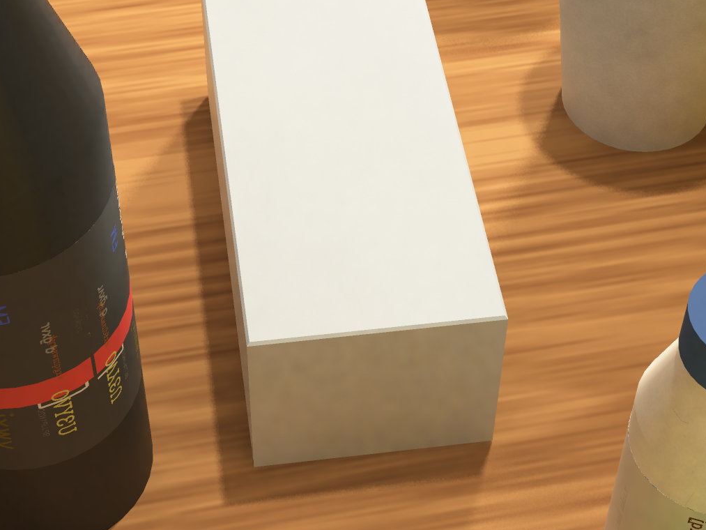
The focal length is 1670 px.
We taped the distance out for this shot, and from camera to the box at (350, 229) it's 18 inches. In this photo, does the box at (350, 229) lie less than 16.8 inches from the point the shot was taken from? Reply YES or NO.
NO
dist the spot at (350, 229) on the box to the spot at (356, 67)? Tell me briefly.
Straight line: 2.6 inches.
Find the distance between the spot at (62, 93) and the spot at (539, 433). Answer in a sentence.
I get 7.6 inches.
